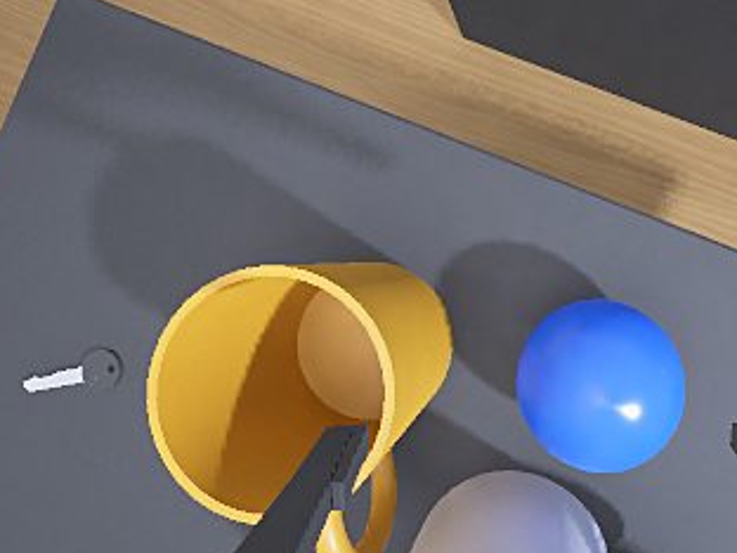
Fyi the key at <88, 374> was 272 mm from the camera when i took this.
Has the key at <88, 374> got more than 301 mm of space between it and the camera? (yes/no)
No

